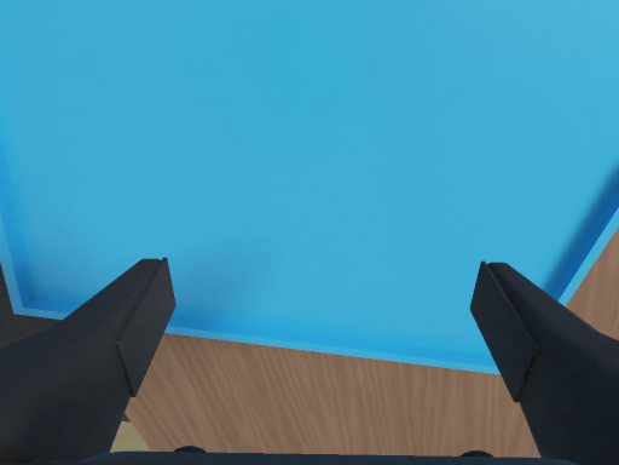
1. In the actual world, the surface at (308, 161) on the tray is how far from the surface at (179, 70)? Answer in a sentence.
My estimate is 64 mm.
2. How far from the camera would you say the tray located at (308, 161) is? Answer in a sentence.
The depth is 189 mm.
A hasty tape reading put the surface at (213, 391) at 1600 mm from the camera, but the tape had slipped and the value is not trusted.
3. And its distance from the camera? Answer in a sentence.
That's 279 mm.
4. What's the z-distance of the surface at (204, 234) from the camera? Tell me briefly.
Maybe 210 mm.
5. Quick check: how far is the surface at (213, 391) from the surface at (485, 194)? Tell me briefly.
204 mm
